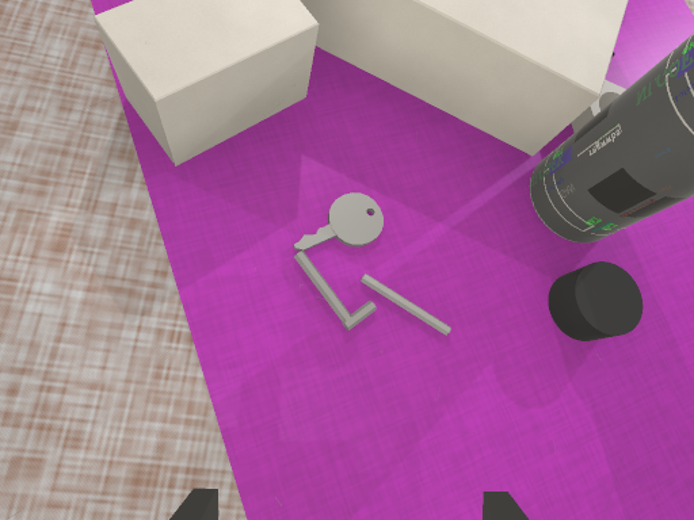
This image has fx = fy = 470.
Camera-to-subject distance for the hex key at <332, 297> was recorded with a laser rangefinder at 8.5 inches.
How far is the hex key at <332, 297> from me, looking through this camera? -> Depth: 8.5 inches.
